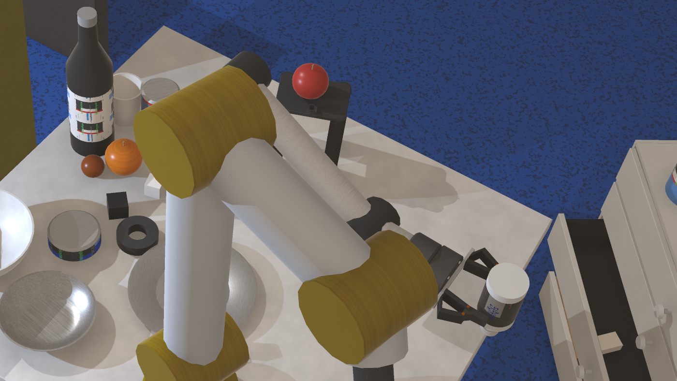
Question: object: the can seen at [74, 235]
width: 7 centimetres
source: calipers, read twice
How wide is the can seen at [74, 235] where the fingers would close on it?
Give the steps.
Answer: Real span = 7.0 cm, as given
No estimate is needed, so the answer is 7.0 cm.
